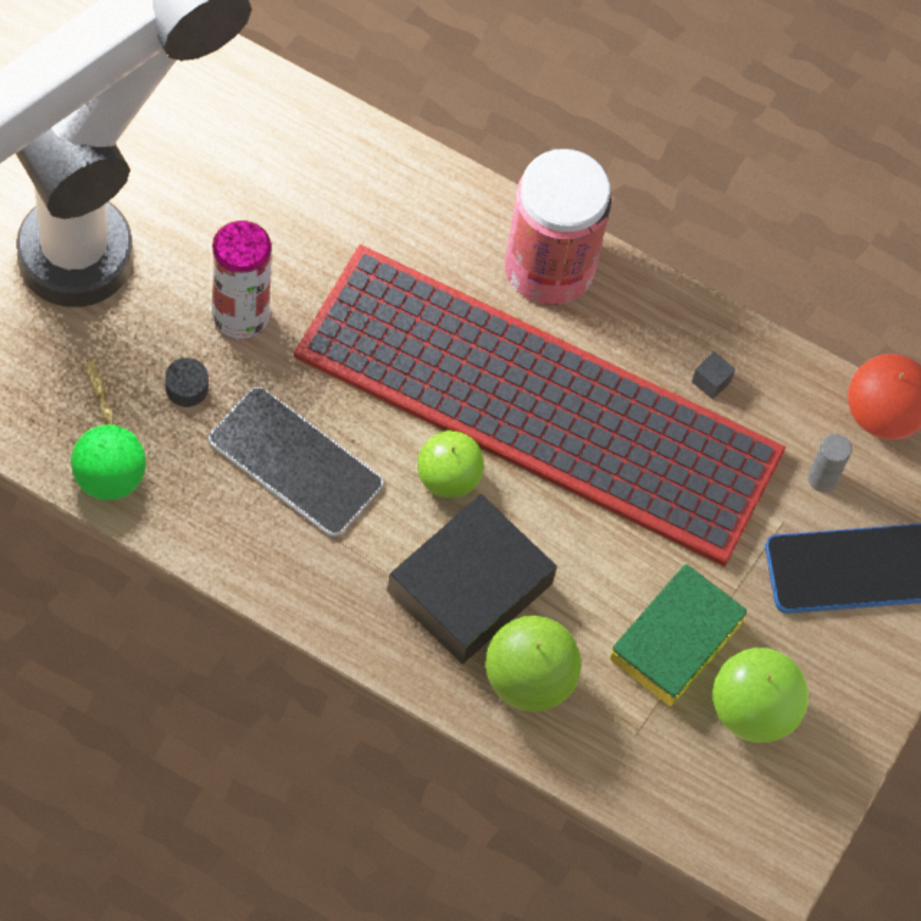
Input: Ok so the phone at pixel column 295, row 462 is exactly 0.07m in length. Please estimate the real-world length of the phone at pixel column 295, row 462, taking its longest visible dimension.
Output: 0.07m
